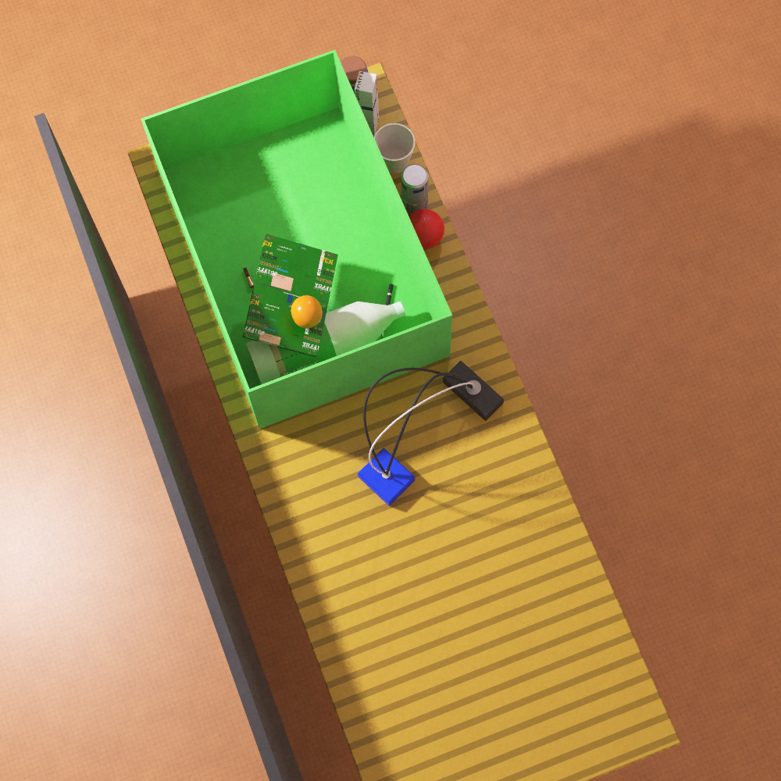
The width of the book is 0.14 metres.
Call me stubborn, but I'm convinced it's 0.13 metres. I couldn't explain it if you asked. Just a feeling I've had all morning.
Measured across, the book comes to 0.14 metres.
